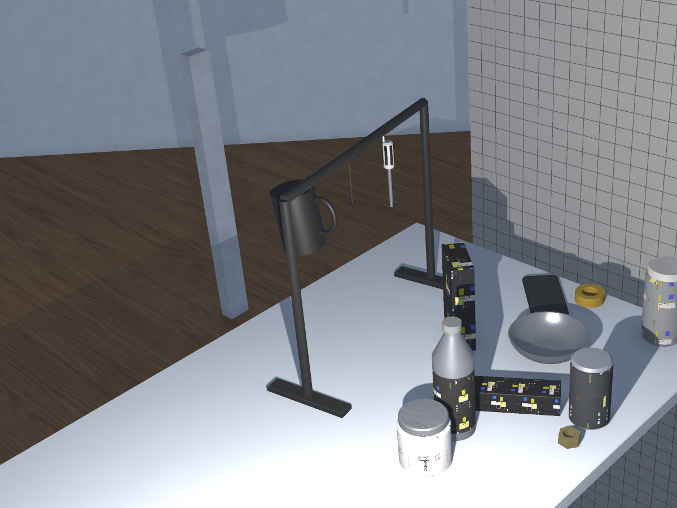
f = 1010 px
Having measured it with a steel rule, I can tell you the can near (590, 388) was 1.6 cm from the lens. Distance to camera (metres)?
1.6 cm can't be right. It looks like about 1.59 meters.
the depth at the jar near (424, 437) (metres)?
approximately 1.54 meters
